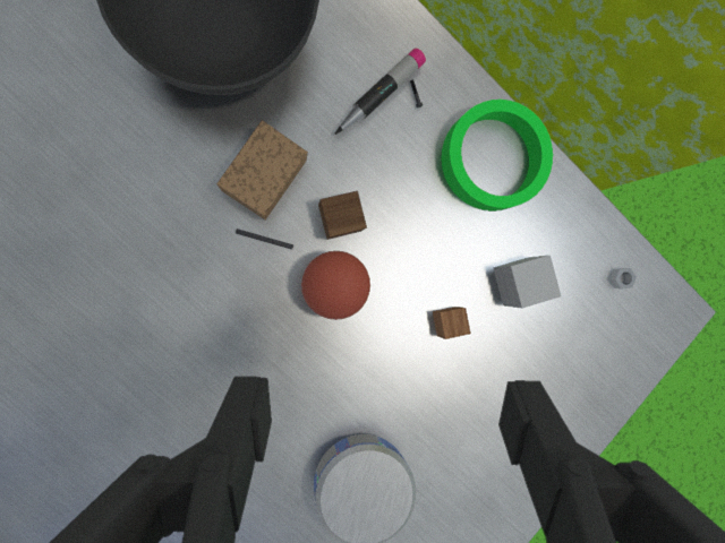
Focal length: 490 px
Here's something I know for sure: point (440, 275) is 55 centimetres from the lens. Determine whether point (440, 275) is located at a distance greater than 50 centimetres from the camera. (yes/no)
yes
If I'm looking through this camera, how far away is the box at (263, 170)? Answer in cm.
48.3
